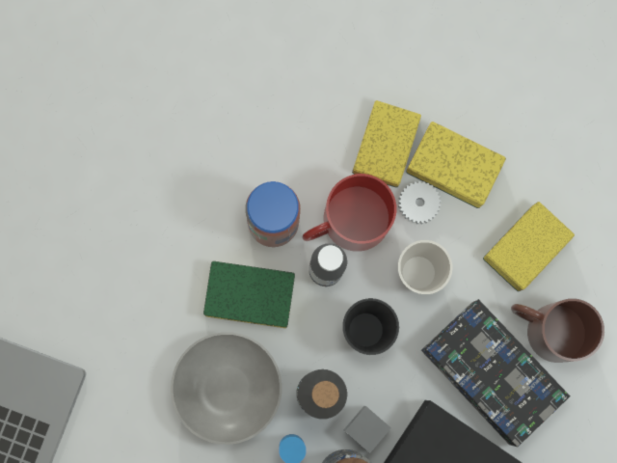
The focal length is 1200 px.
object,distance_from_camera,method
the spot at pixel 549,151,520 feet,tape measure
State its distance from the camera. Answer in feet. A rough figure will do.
I think there's been a mix-up: it looks like 5 feet, not 520 feet.
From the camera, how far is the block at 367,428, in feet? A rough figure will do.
~5 feet
